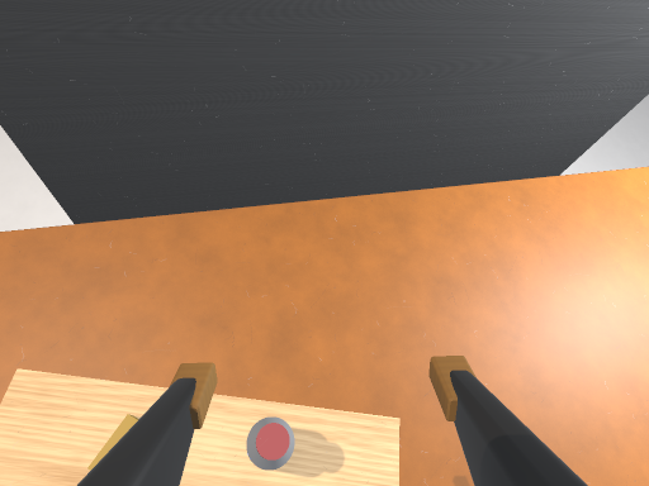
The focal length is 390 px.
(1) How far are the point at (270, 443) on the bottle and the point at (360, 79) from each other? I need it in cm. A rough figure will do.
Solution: 60 centimetres.
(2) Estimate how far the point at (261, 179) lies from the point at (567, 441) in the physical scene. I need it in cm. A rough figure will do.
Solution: 72 centimetres.
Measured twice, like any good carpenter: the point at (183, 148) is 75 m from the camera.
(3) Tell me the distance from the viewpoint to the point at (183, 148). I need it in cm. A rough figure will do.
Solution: I think there's been a mix-up: it looks like 75 centimetres, not 75 m.
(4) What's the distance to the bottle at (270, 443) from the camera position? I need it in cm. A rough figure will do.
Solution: 35 centimetres.
